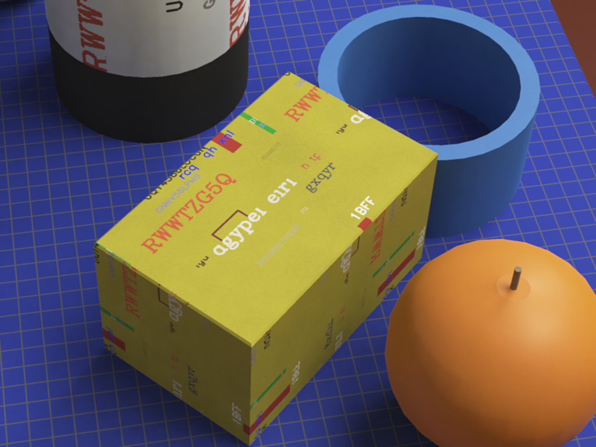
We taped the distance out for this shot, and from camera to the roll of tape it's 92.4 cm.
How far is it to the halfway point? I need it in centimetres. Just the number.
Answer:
46.2
